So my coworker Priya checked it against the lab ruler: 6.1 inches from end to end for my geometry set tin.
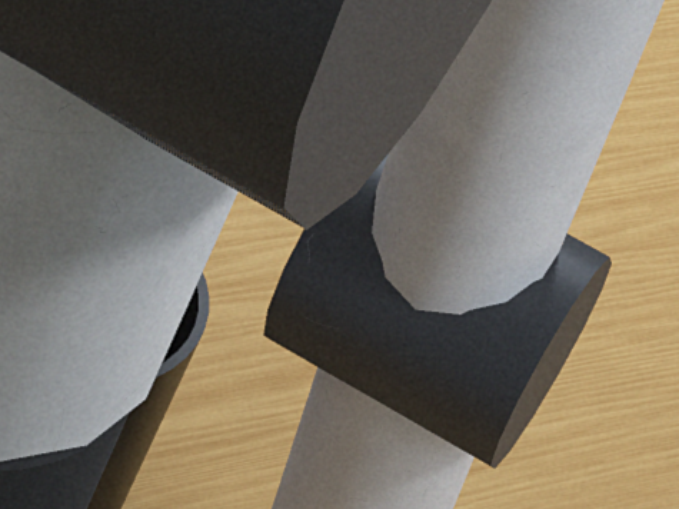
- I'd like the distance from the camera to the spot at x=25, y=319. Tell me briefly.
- Depth: 10.5 inches.
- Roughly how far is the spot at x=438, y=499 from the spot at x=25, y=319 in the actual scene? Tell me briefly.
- Roughly 18.5 inches.
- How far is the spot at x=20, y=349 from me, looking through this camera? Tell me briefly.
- It's 10.6 inches away.
